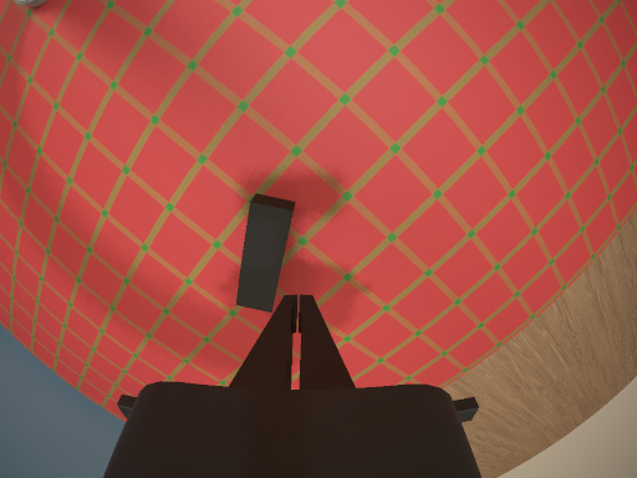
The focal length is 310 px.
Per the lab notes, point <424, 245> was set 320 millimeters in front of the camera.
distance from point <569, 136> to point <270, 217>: 343 millimeters
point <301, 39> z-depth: 234 millimeters
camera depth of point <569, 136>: 261 millimeters
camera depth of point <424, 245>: 320 millimeters
